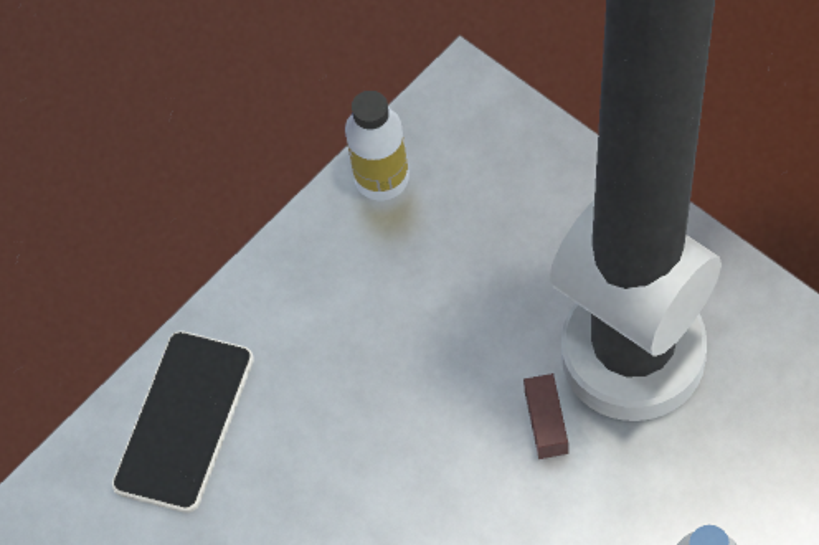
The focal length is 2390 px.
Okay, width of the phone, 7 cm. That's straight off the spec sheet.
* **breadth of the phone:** 7 cm
